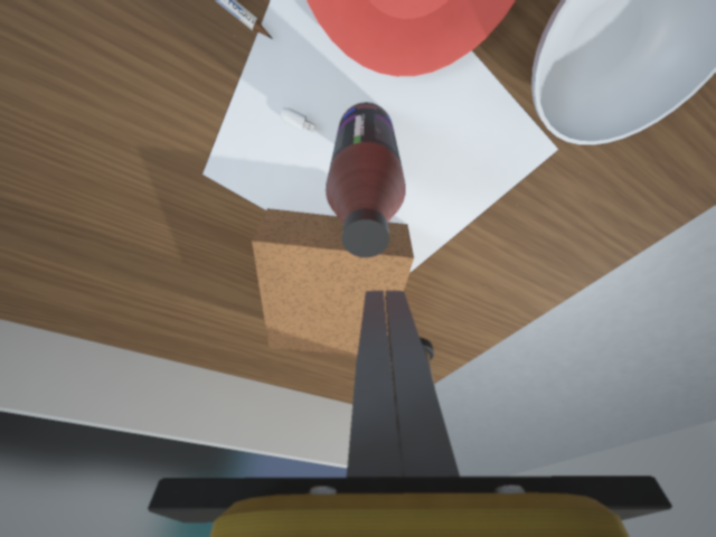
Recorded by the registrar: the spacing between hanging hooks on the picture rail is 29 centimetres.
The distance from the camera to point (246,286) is 51 centimetres.
